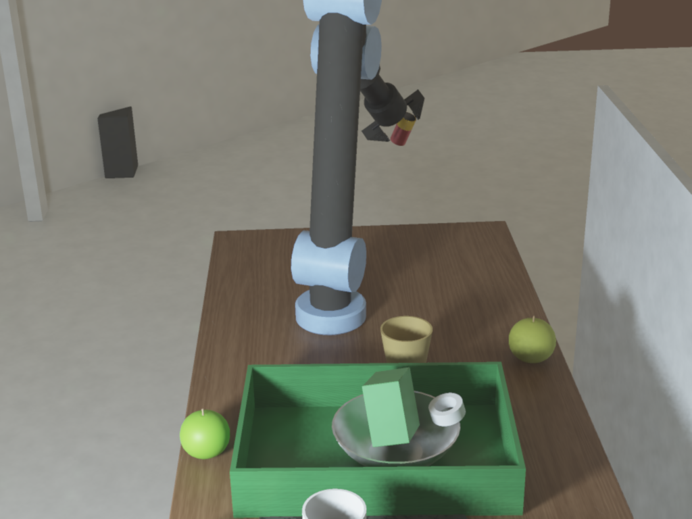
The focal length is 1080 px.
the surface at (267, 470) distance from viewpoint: 139 cm
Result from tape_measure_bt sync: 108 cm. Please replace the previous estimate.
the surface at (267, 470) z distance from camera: 108 cm
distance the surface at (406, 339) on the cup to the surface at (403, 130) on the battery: 43 cm
